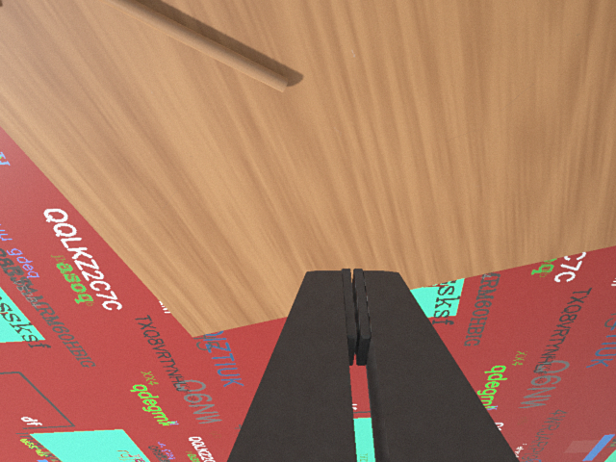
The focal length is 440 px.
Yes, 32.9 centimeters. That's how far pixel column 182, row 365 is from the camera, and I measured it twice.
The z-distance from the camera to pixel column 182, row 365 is 32.9 centimeters.
